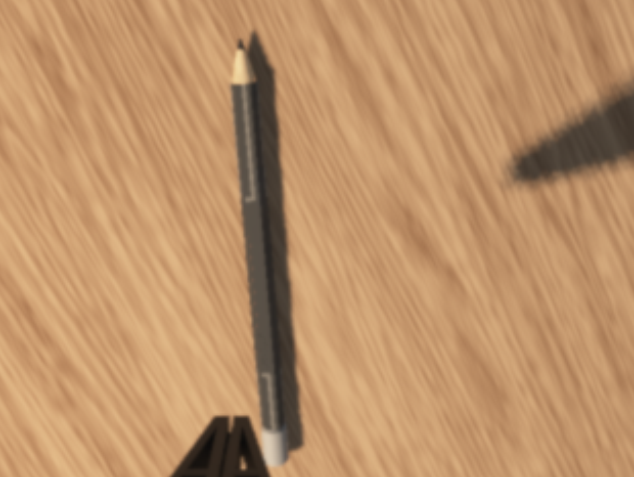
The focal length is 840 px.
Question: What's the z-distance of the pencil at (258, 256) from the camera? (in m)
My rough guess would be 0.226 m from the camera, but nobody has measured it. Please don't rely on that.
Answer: 0.245 m

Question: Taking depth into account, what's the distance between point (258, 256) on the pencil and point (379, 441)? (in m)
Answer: 0.075 m

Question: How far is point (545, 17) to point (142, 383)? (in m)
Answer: 0.164 m

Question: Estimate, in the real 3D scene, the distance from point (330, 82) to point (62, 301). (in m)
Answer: 0.106 m

